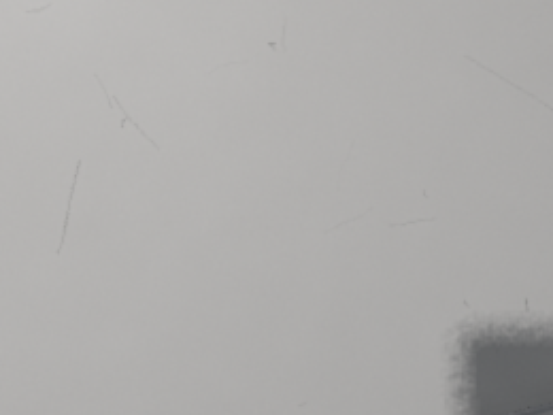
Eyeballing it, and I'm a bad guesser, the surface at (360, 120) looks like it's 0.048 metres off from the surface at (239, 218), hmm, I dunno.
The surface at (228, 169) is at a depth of 0.225 metres.
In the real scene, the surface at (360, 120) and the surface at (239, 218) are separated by 0.049 metres, point to point.
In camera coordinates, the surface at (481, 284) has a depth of 0.241 metres.
